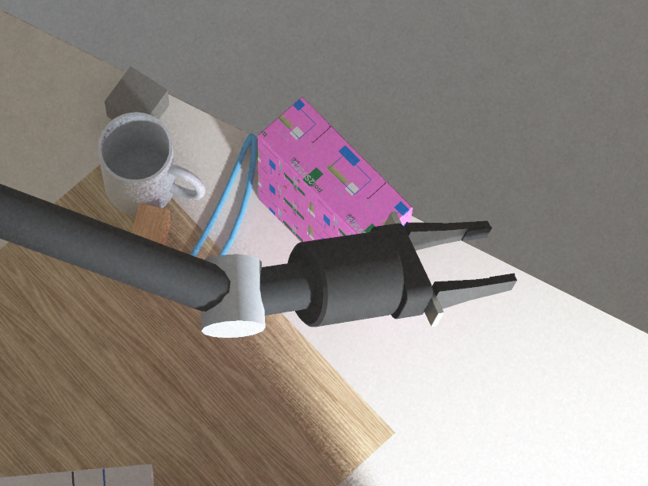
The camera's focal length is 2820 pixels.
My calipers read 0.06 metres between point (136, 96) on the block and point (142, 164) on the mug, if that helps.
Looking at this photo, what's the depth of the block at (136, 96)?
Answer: About 2.36 metres
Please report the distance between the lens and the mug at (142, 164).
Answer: About 2.38 metres
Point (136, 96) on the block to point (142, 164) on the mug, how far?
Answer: 0.06 metres
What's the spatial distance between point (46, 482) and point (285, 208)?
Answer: About 0.3 metres
